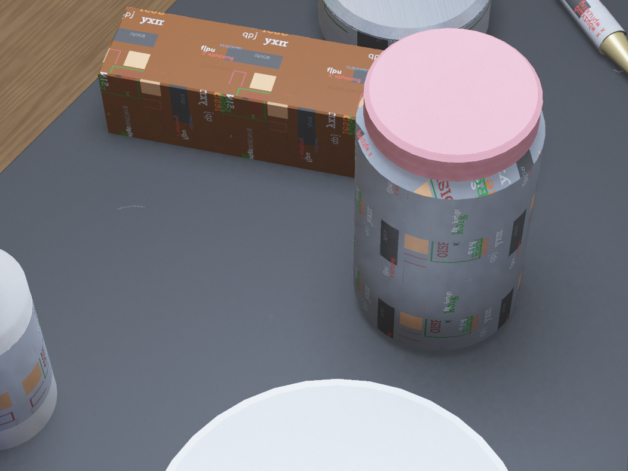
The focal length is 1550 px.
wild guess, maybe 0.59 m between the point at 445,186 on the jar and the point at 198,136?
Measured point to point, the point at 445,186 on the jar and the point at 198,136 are 0.184 m apart.
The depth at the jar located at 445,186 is 0.57 m.
